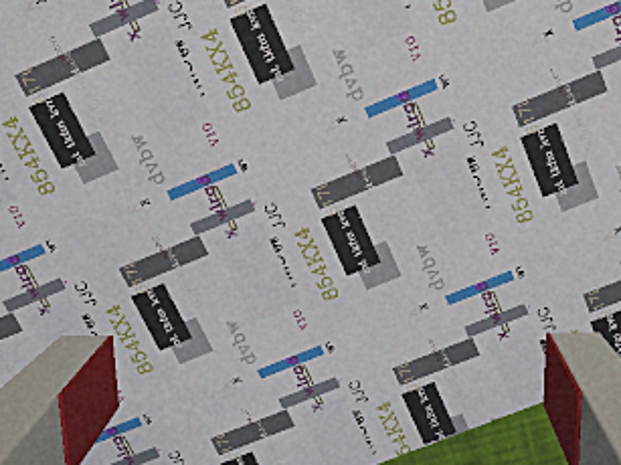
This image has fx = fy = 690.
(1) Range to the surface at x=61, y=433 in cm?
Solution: 11.3
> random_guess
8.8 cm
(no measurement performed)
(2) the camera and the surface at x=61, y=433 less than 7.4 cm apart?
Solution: no
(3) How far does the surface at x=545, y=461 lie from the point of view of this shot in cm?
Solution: 20.5
